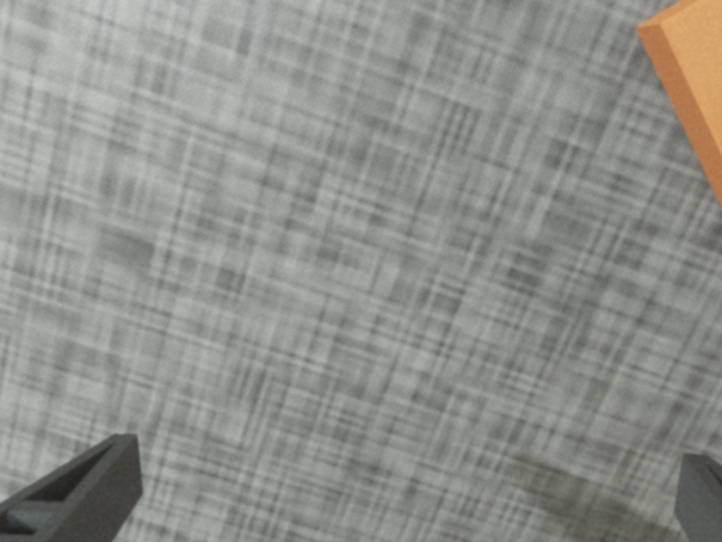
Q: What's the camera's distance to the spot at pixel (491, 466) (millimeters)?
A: 216 mm
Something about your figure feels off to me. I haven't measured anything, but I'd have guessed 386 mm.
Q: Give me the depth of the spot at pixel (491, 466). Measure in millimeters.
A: 216 mm
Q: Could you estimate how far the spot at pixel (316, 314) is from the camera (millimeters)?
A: 206 mm
